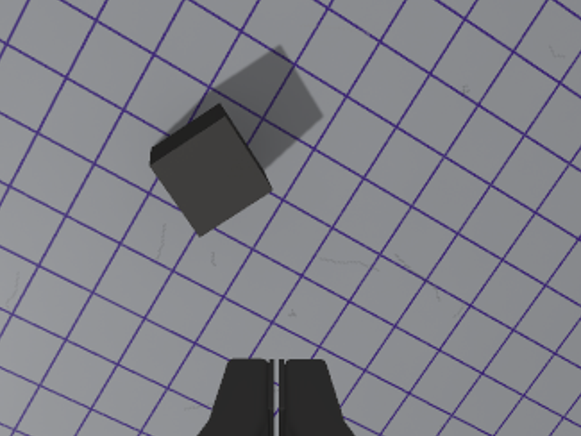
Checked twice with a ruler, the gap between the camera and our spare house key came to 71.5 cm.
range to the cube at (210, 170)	25 cm.
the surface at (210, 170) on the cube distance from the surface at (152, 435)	10.6 cm.
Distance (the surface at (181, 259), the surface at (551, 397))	14.6 cm.
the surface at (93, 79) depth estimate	26.4 cm.
